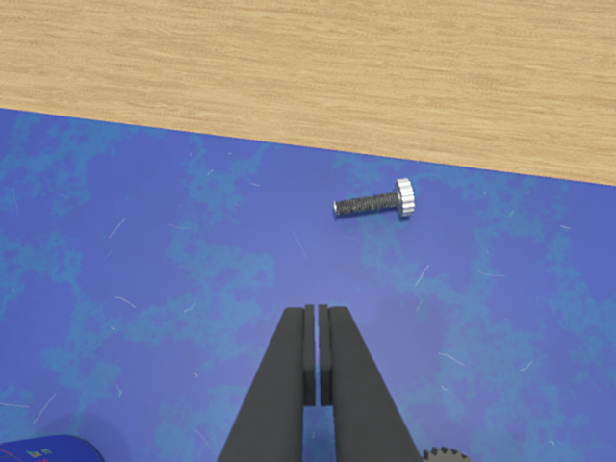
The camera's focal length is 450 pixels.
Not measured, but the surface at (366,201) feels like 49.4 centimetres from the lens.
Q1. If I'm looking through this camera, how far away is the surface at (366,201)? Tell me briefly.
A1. Close to 28.4 centimetres.

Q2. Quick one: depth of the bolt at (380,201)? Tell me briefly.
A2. Roughly 28.2 centimetres from the viewpoint.

